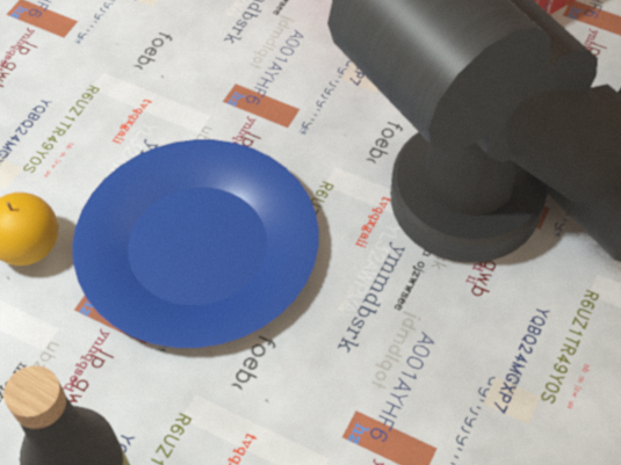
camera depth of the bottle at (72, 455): 60.9 cm
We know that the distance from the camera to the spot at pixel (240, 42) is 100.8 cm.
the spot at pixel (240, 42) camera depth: 100.8 cm
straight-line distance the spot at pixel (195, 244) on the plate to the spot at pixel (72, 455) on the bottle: 30.1 cm
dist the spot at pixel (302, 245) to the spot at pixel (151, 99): 22.1 cm
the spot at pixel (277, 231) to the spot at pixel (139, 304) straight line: 13.1 cm
